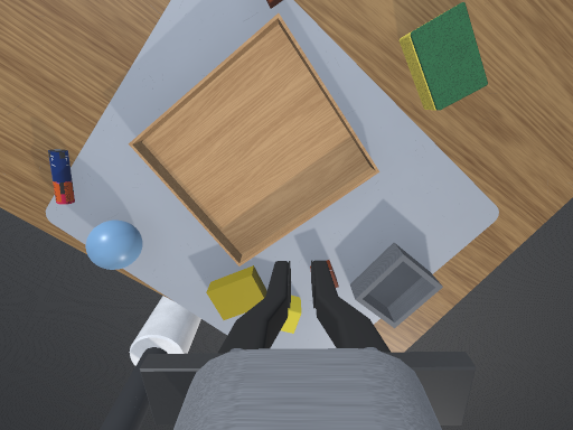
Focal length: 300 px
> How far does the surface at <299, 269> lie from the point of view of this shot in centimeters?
I'd say 46cm.
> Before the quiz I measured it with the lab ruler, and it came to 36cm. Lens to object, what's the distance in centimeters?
36cm.
